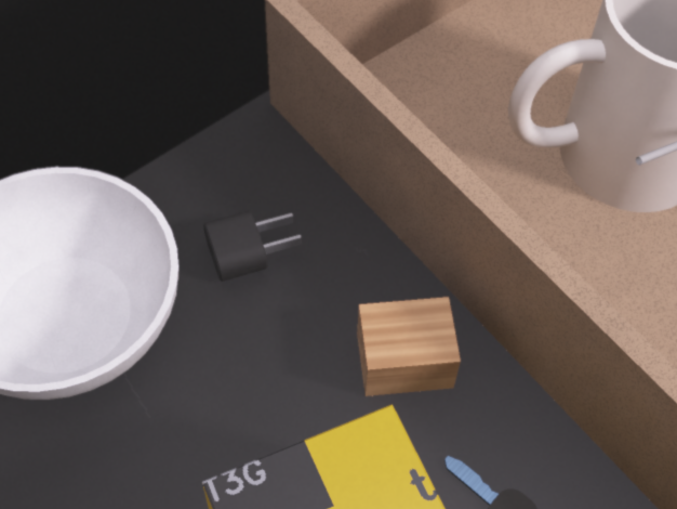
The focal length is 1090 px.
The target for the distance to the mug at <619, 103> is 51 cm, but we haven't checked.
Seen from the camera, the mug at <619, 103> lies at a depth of 47.7 cm.
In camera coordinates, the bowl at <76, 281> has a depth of 50.2 cm.
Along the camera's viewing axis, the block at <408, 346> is 46.2 cm out.
